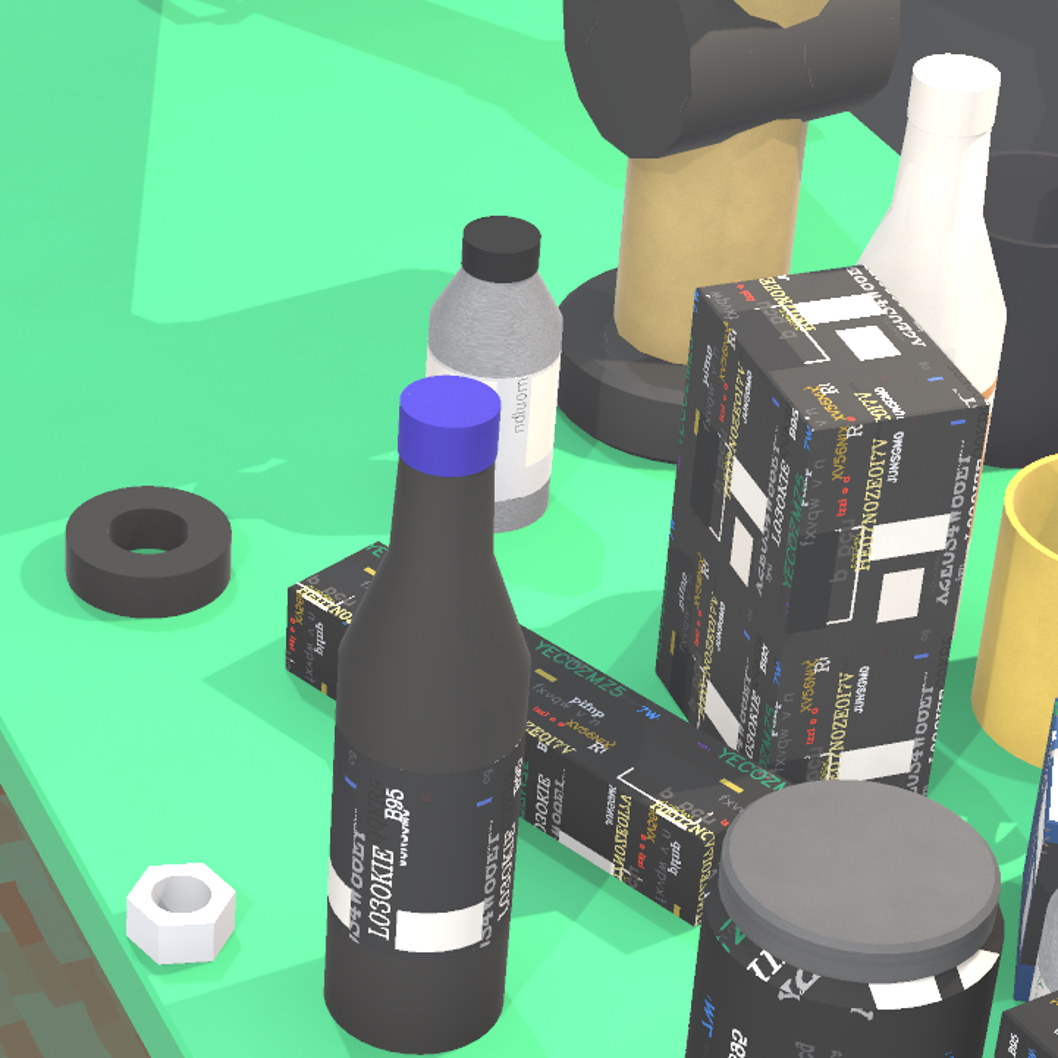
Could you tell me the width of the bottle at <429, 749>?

5.8 centimeters

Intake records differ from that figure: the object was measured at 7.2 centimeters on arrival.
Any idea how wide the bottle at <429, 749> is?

7.2 centimeters

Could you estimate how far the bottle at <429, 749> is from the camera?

135.6 centimeters

